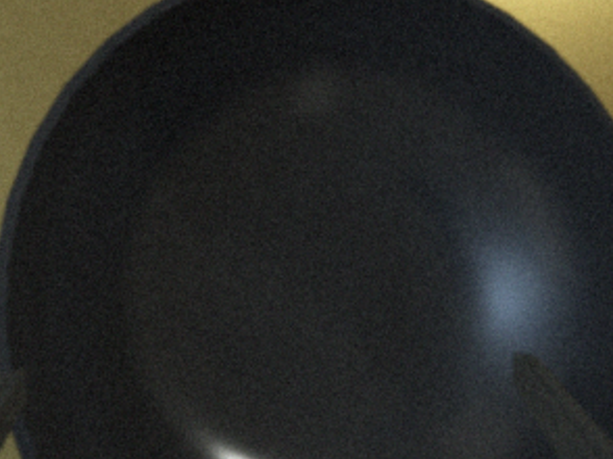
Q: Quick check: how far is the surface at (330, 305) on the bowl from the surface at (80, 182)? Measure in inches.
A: Straight line: 3.3 in.
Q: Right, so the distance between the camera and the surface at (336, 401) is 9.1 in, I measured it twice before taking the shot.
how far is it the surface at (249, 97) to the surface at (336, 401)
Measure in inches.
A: Straight line: 3.7 in.
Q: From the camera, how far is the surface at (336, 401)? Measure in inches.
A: It's 9.1 in.
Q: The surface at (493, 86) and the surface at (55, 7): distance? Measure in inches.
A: 5.4 in
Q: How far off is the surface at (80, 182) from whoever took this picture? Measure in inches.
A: 7.6 in.
